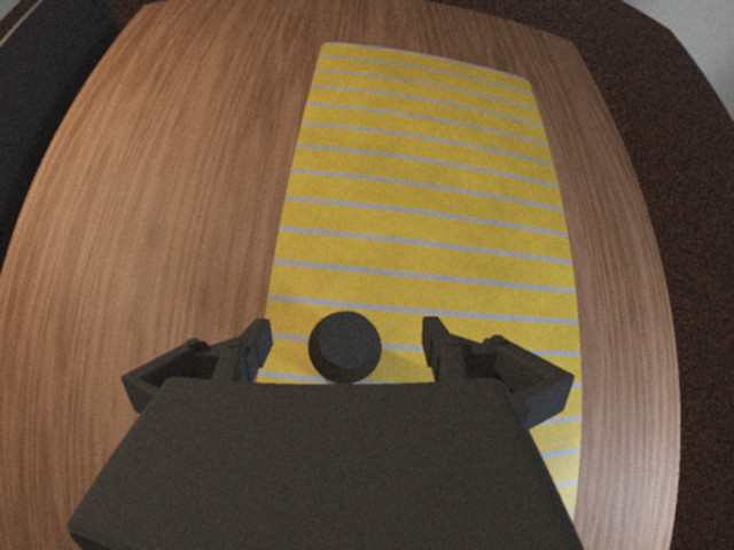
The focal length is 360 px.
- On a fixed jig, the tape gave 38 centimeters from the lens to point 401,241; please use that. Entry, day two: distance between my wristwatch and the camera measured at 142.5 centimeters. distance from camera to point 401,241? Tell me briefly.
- 38 centimeters.
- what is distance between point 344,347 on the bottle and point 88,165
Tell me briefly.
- It comes to 45.2 centimeters.
